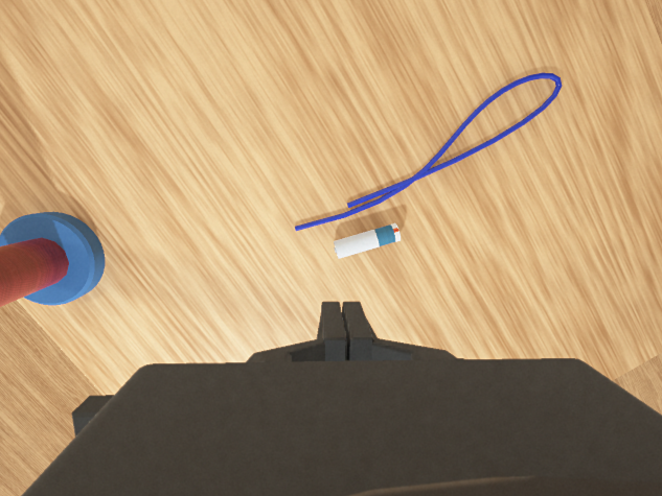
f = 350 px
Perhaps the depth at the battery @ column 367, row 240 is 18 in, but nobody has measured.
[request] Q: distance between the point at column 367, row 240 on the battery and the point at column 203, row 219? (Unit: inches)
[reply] 6.5 in
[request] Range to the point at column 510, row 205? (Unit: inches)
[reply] 14.3 in
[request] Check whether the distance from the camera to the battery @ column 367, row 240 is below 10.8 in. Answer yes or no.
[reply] No
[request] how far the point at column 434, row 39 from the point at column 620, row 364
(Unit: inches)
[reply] 16.3 in
